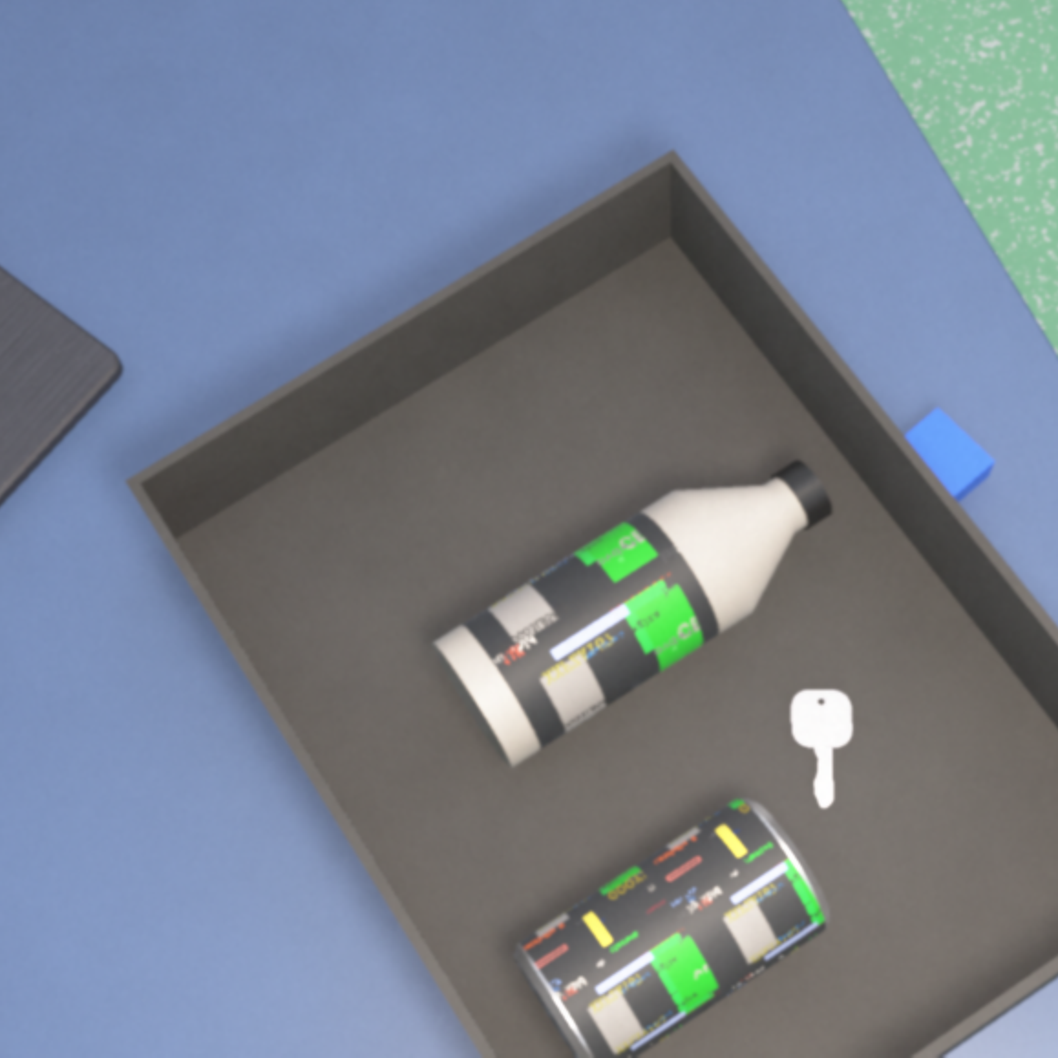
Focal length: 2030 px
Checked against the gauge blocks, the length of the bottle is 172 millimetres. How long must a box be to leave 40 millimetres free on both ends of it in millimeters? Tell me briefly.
Going by the figure you gave, it's 252 millimetres.
